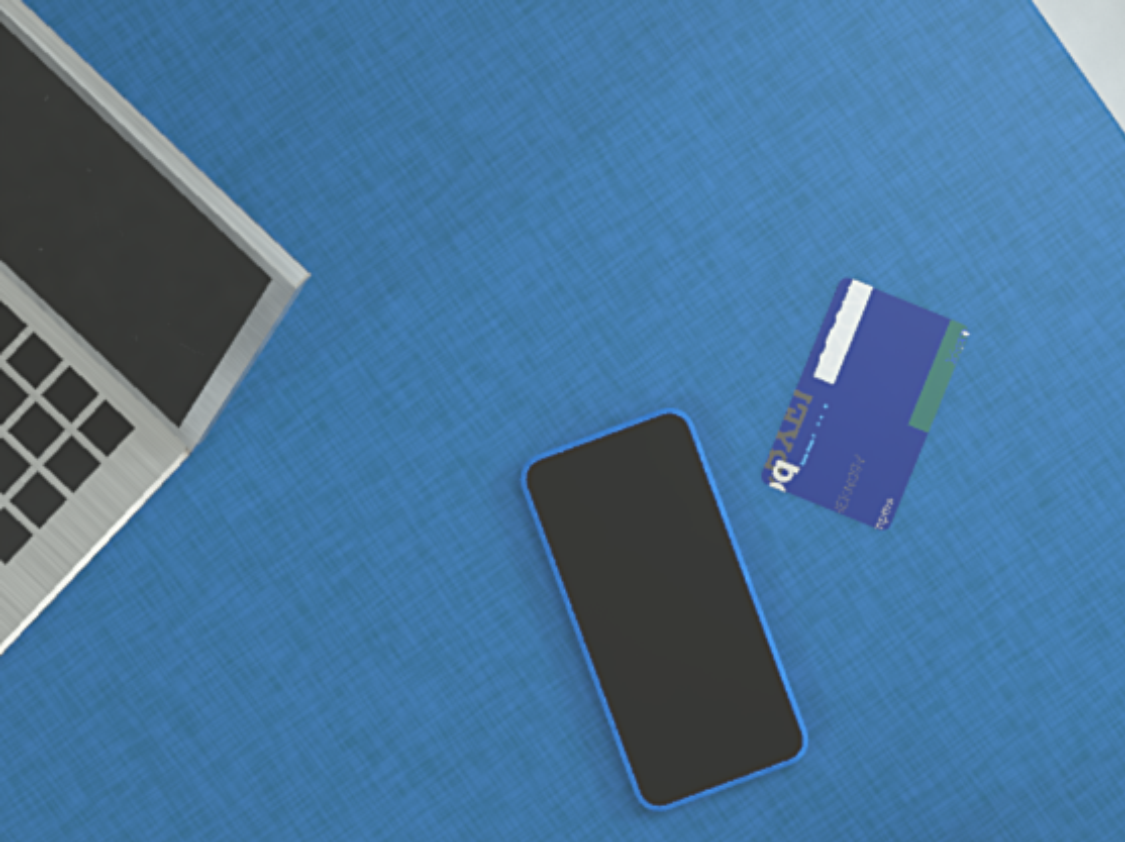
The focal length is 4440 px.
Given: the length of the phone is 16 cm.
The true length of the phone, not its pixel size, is 16 cm.
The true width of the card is 6 cm.
